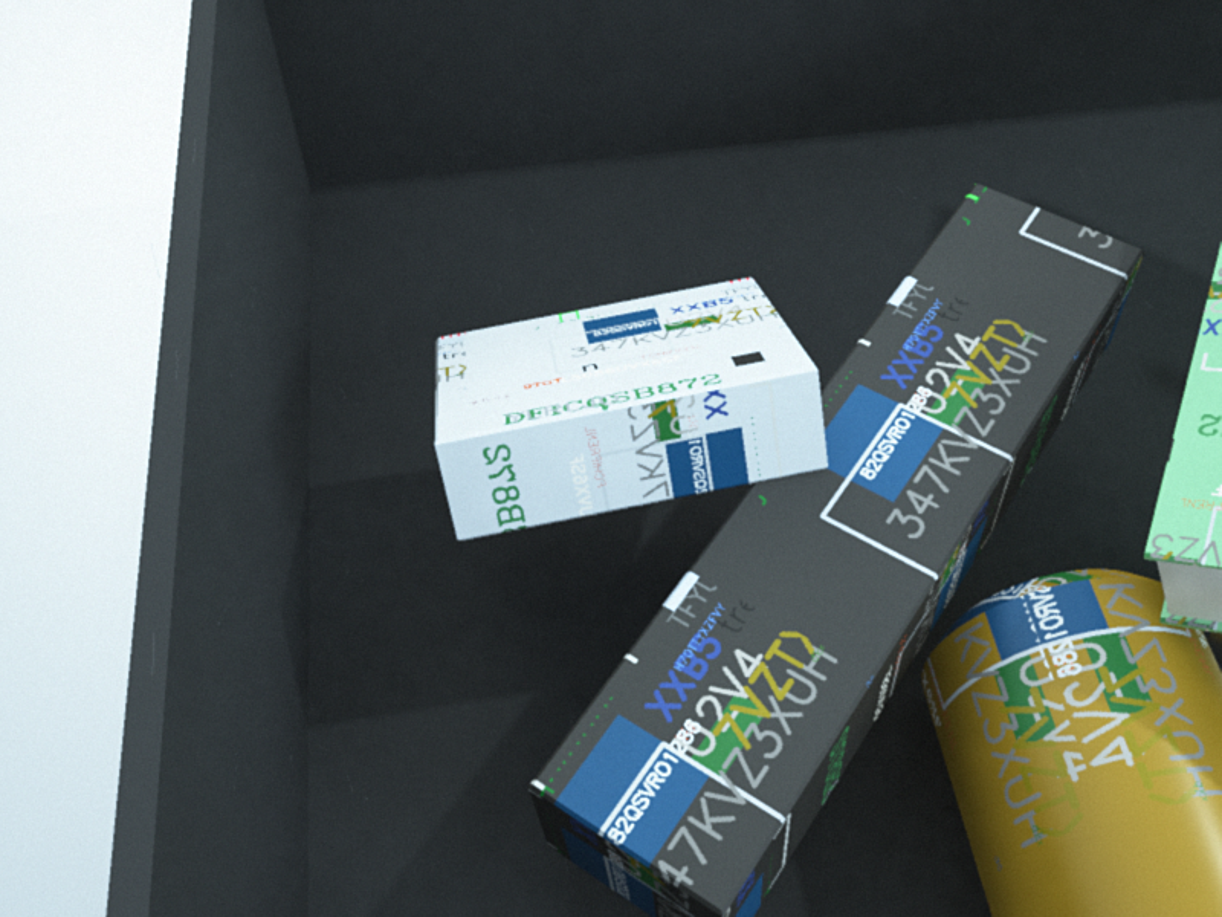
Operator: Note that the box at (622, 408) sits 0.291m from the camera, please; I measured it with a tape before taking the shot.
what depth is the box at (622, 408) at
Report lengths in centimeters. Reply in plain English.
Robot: That's 29.1 centimetres.
